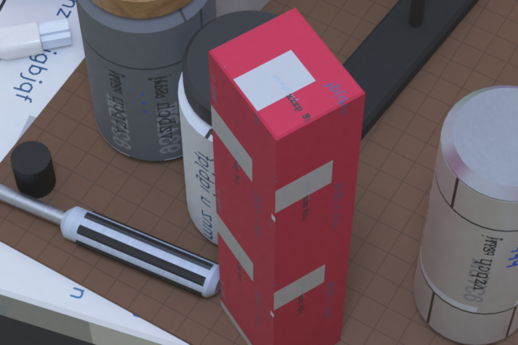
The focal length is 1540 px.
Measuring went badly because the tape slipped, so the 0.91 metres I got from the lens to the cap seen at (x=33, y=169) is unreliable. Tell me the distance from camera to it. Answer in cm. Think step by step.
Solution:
Actual size: about 2.8 cm
Opposite edges: (26, 141), (40, 197)
Apparent size = sqrt((40 - 26)^2 + (197 - 141)^2) = 58 px
Depth = focal length * actual size / apparent size = 1540 * 2.8 / 58 = 74.3 cm
